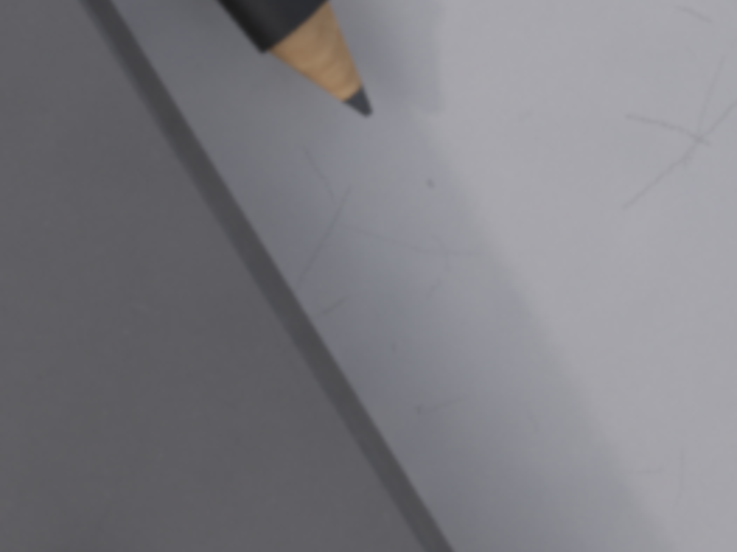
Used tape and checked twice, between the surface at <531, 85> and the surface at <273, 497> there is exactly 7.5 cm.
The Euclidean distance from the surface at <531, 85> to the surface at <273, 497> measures 7.5 cm.
